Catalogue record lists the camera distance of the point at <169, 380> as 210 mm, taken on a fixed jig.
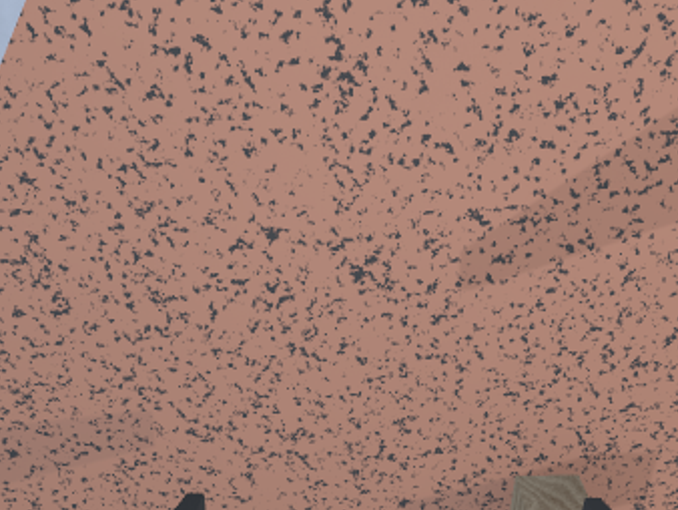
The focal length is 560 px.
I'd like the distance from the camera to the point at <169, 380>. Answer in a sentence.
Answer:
The z-distance from the camera to the point at <169, 380> is 210 mm.
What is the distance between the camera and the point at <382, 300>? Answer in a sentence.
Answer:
The camera sees the point at <382, 300> at a depth of 193 mm.
